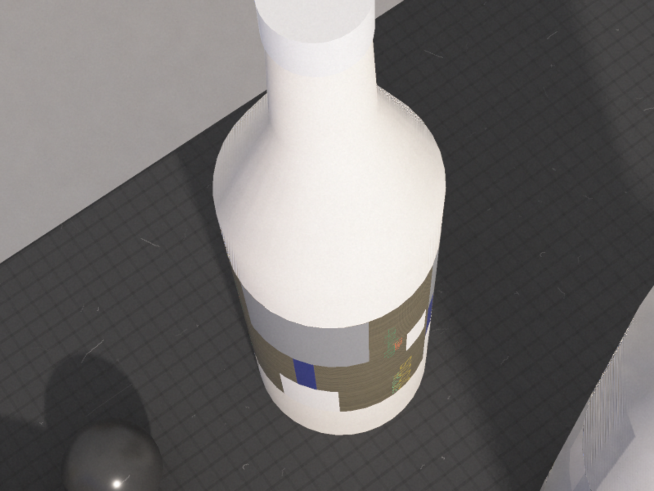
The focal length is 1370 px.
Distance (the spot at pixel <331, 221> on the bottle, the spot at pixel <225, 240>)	5.4 cm
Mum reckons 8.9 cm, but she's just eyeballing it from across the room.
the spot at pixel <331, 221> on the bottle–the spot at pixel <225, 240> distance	5.4 cm
